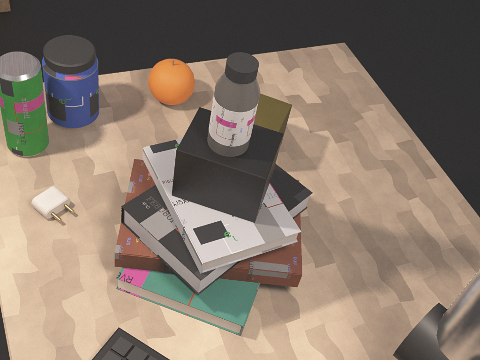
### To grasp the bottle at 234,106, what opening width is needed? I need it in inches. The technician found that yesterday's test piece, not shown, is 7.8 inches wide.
1.7 inches

